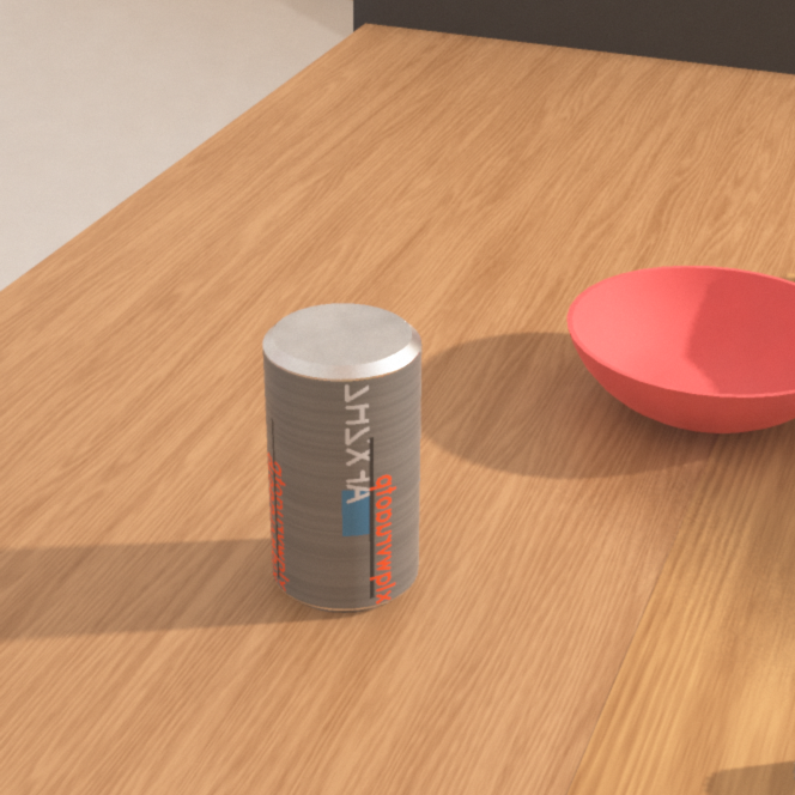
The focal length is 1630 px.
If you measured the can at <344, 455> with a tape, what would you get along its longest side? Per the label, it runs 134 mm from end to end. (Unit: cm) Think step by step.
Physical span = 13.4 cm (from the question)
No estimate is needed, so the answer is 13.4 cm.
